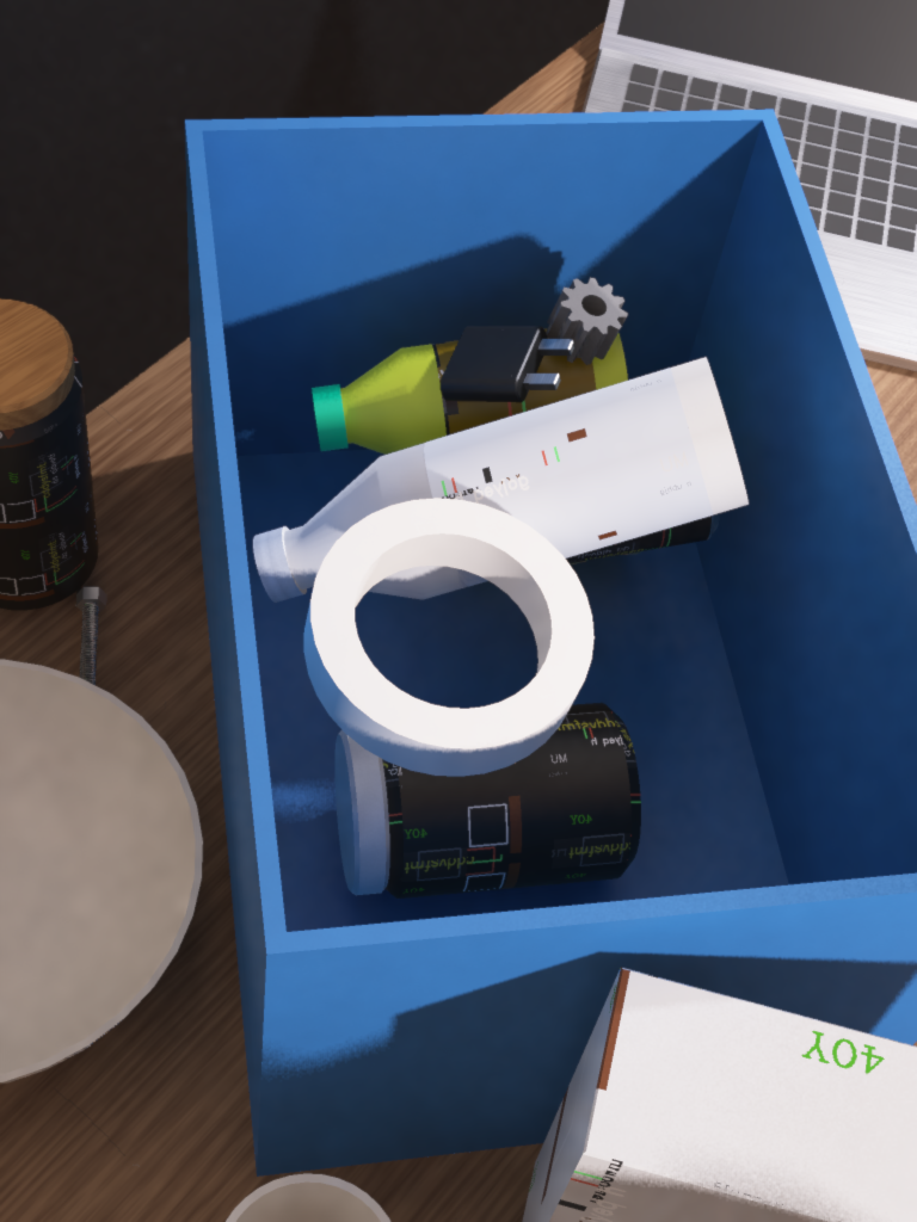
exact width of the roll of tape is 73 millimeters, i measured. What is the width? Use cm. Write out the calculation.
Physical size ~ 7.3 cm (as stated)
There's nothing to calculate: the width is 7.3 cm.
